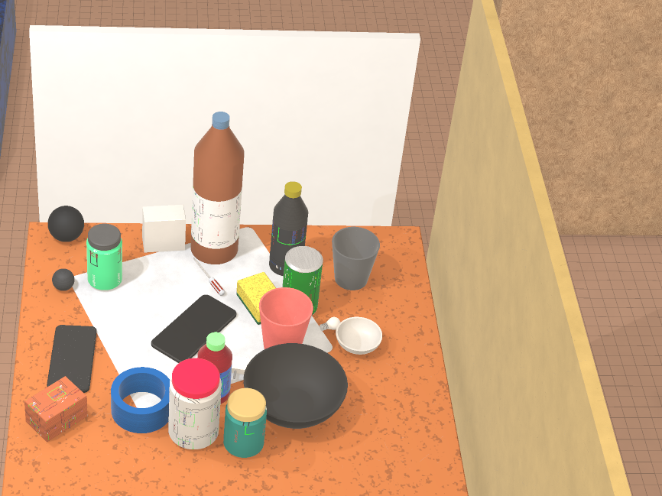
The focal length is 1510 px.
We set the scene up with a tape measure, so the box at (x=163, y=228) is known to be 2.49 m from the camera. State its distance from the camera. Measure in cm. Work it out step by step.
Distance: about 249.0 cm (as stated)
There's nothing to calculate: the depth is 249.0 cm.
